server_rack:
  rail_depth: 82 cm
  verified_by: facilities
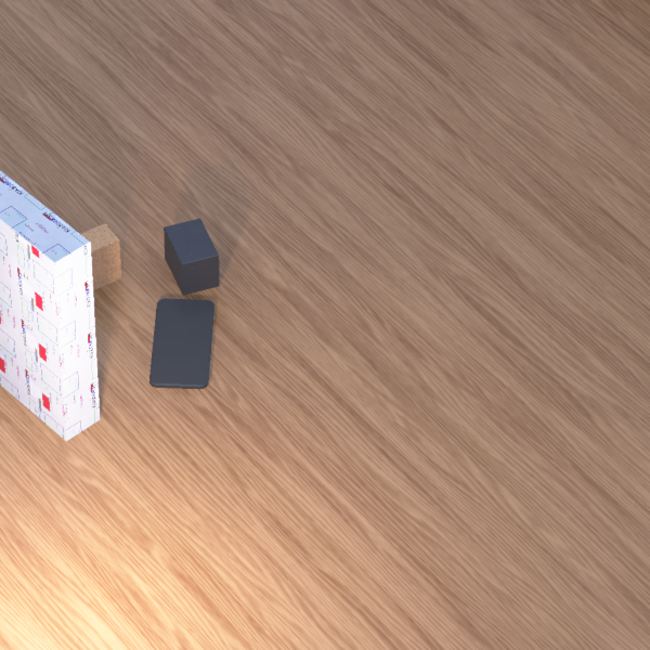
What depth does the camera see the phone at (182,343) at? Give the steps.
Real size ≈ 7.6 cm
Endpoints: (153, 341), (210, 346)
Size in the image = sqrt((210 - 153)^2 + (346 - 341)^2) = 57 px
Focal length ≈ 3120 px
Distance = focal length * real size / size in the image = 3120 * 7.6 / 57 = 416.0 cm
